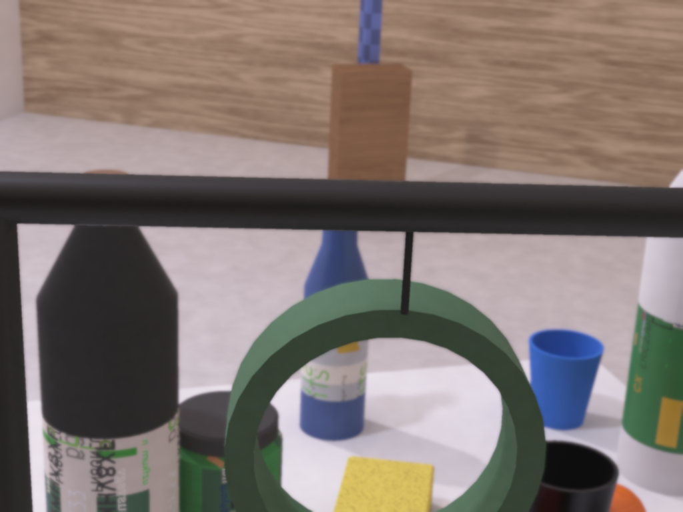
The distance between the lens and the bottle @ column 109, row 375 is 69.6 cm.
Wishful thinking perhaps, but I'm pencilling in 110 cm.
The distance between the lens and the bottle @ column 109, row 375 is 69.6 cm.
